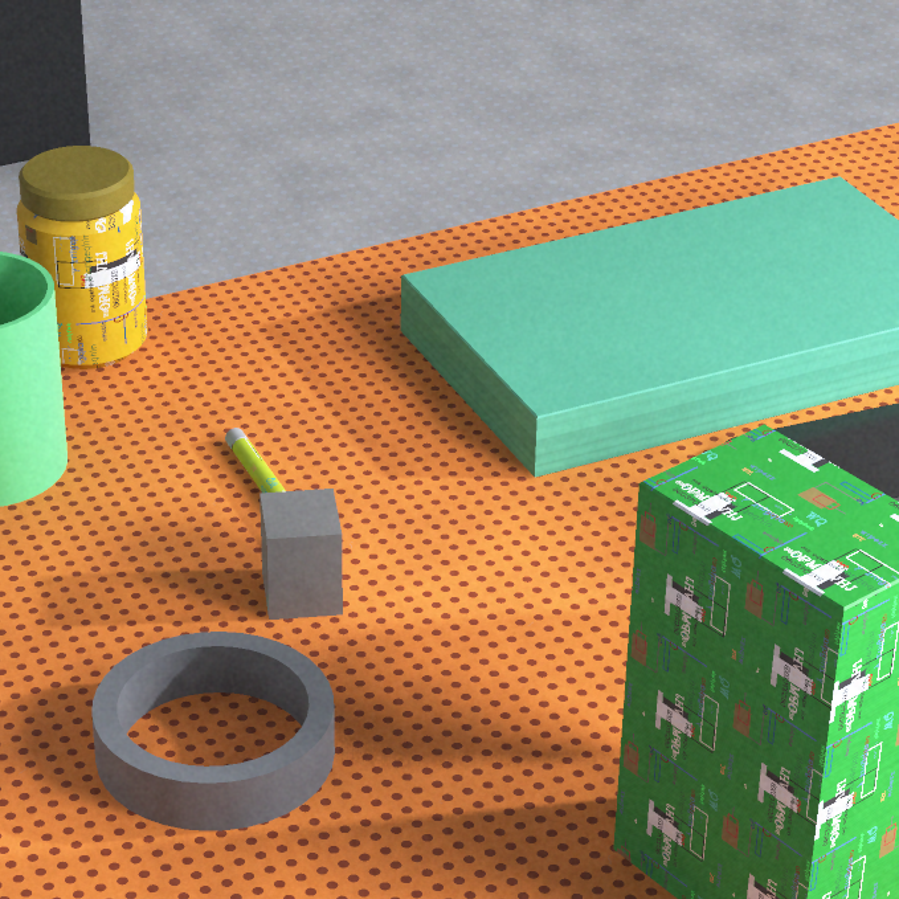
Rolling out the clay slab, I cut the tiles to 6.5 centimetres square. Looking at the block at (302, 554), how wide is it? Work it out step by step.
Depth ≈ 108.8 cm
Edges: (262, 556), (342, 551)
Size in the image = √((342 − 262)² + (556 − 551)²) = 80 px
Focal length ≈ 2580 px
Physical size = depth × size in the image / focal length = 108.8 × 80 / 2580 = 3.4 cm
